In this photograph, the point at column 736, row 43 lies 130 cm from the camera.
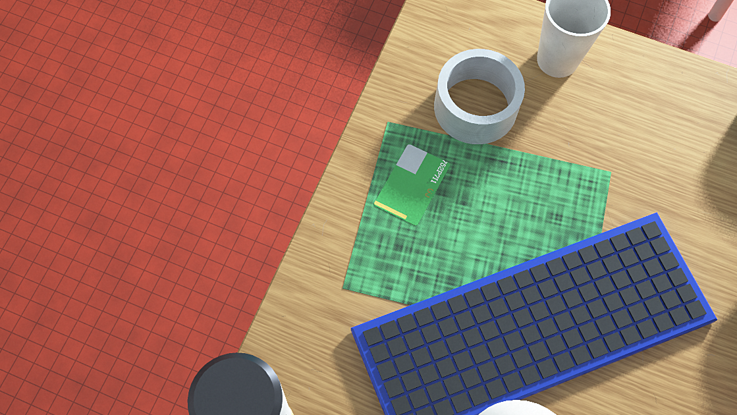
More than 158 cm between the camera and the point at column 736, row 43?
No.
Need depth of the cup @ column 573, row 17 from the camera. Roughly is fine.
It's 74 cm away.
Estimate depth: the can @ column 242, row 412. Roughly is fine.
The camera is 35 cm from the can @ column 242, row 412.
